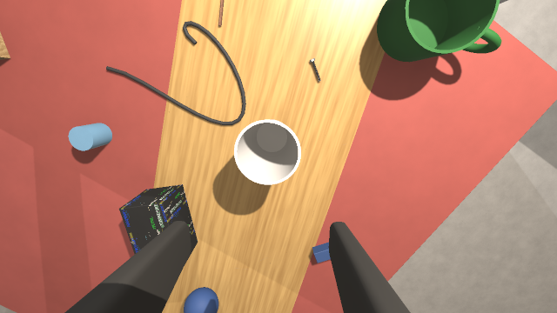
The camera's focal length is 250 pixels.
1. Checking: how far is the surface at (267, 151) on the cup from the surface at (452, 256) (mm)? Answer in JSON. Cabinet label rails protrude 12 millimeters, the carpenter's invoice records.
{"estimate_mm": 1292}
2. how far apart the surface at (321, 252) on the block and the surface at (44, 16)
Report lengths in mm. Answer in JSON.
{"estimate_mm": 493}
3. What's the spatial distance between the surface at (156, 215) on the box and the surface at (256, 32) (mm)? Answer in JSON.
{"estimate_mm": 265}
